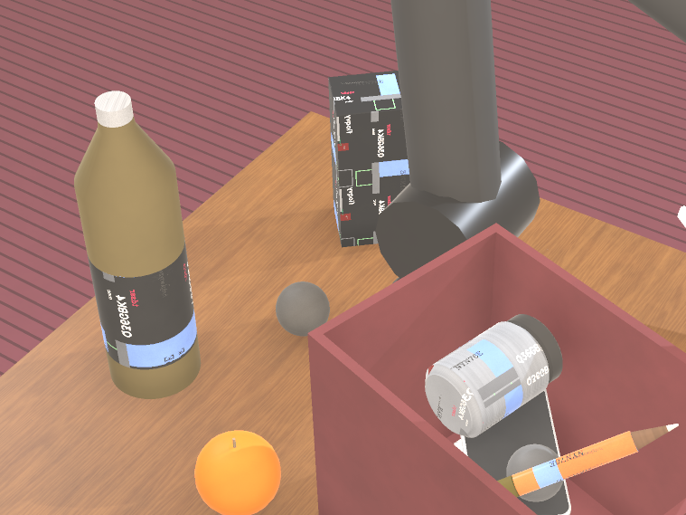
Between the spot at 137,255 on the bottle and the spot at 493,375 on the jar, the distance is 33.6 cm.
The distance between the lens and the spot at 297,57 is 330.2 cm.
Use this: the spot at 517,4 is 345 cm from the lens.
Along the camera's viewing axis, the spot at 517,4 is 345 cm out.
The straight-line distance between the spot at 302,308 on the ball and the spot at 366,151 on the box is 17.6 cm.
